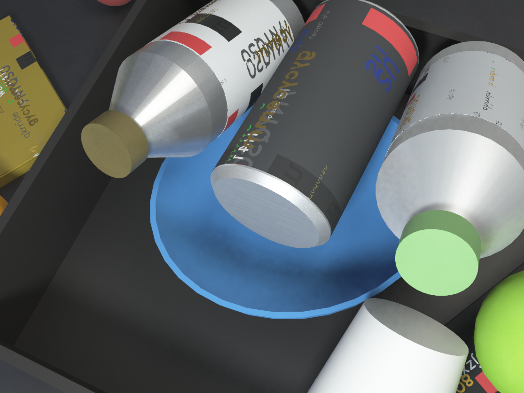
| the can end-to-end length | 13.2 centimetres |
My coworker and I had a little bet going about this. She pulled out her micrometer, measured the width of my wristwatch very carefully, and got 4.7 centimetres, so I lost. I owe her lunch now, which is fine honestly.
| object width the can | 6.3 centimetres |
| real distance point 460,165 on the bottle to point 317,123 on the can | 8.1 centimetres |
